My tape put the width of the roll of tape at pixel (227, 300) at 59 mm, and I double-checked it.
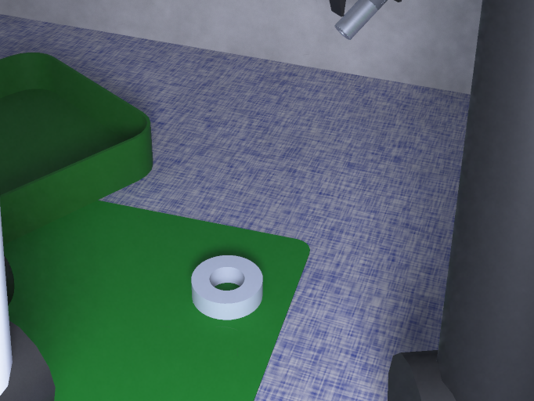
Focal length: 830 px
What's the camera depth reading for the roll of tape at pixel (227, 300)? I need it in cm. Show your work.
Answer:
True size = 5.9 cm (given)
Edges: (192, 287), (262, 287)
Size in pixels = 262 - 192 = 70 px
Depth = focal length · true size / size in pixels = 830 · 5.9 / 70 = 70.0 cm
